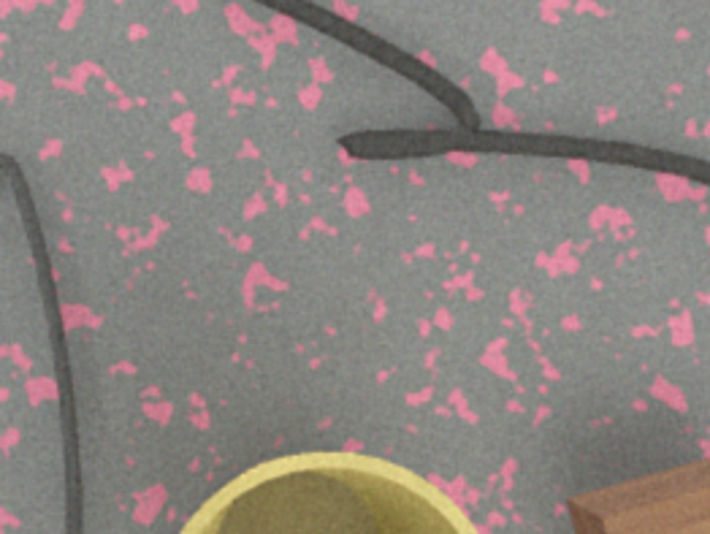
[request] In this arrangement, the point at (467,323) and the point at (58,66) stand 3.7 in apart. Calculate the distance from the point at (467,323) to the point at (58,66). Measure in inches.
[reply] 3.7
